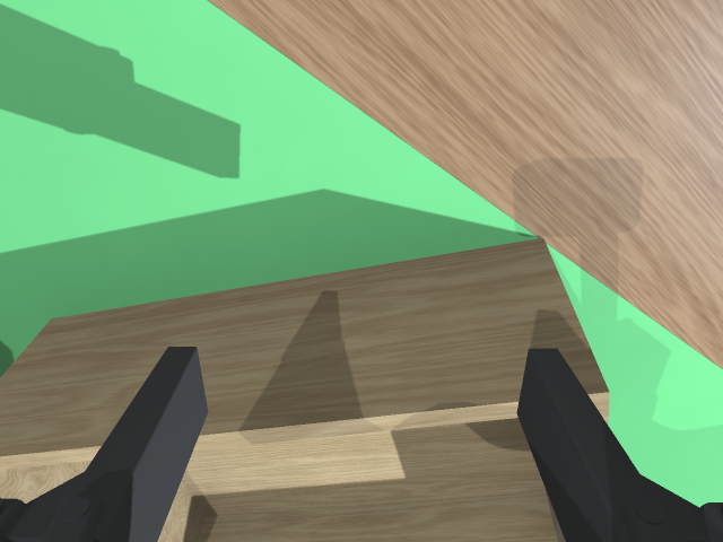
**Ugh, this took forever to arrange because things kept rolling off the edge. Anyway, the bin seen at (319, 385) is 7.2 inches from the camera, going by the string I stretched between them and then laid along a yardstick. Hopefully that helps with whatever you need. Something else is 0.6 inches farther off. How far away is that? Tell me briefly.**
It works out to 7.8 inches.

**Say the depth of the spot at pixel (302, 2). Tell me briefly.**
Depth: 7 inches.

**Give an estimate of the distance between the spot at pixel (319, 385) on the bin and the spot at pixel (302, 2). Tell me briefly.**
5.3 inches

